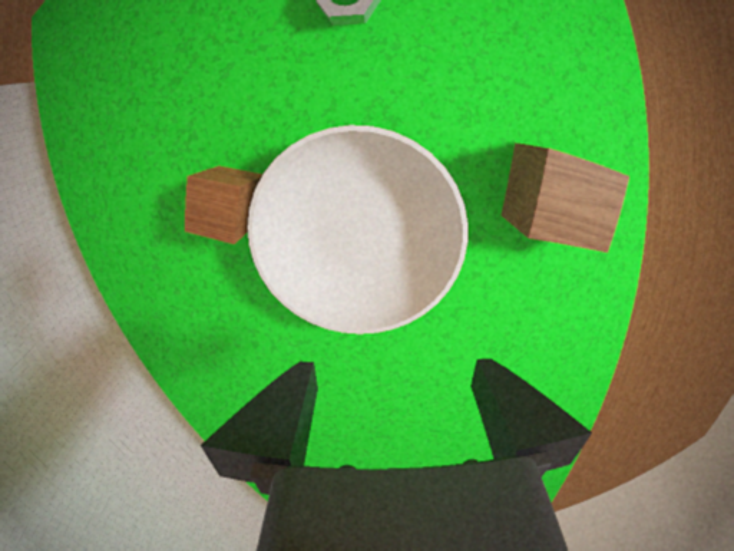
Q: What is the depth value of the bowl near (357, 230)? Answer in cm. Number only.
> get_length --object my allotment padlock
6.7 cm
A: 23
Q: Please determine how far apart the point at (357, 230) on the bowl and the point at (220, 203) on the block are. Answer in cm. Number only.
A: 10.1
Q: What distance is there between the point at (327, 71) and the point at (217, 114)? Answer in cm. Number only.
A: 8.9
